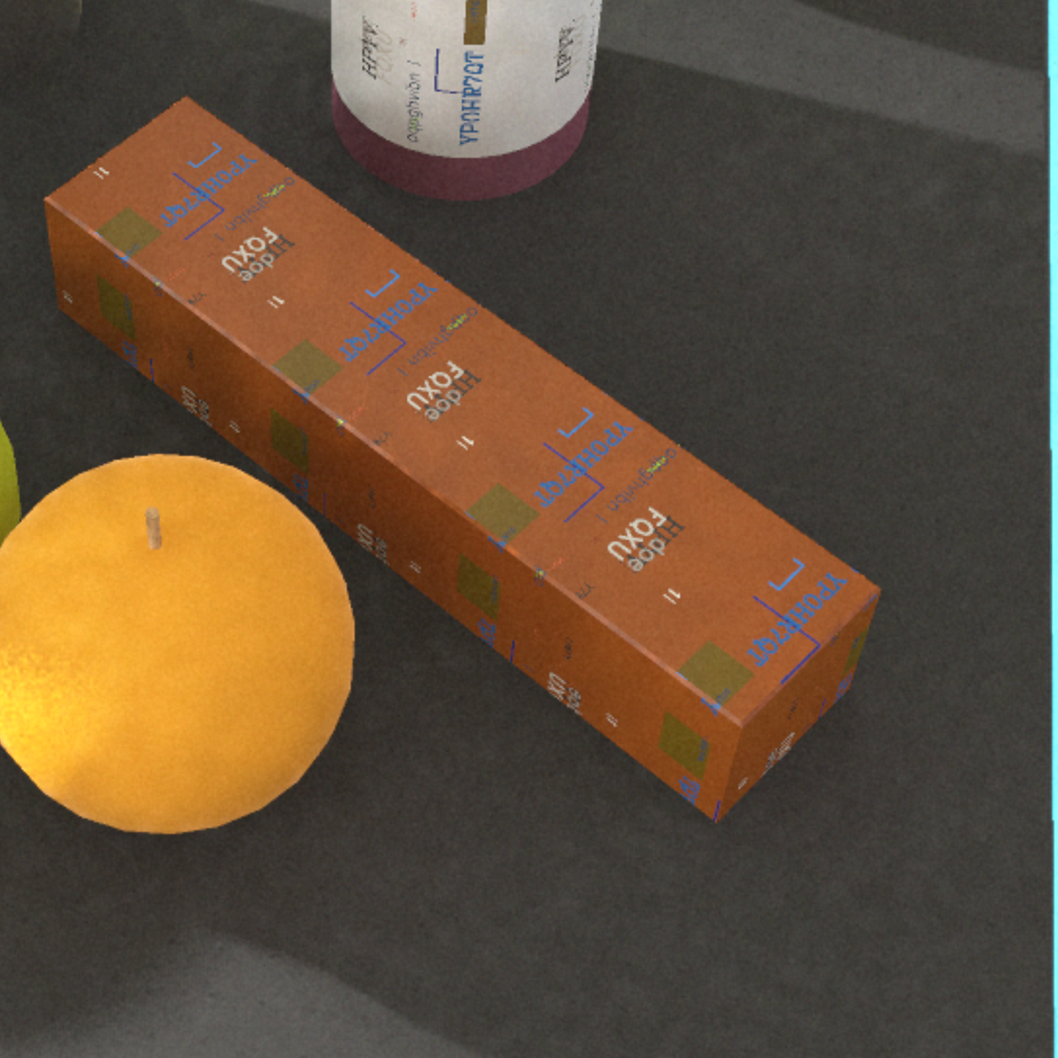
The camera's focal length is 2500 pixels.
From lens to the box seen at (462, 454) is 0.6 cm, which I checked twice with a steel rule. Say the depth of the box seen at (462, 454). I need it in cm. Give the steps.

0.6 cm can't be right, so I'll go by the picture.
True size: about 5.7 cm
Edge pixels: (366, 546), (528, 339)
Apparent size = sqrt((528 - 366)^2 + (546 - 339)^2) = 263 px
Distance from the camera = focal length * true size / apparent size = 2500 * 5.7 / 263 = 54.2 cm
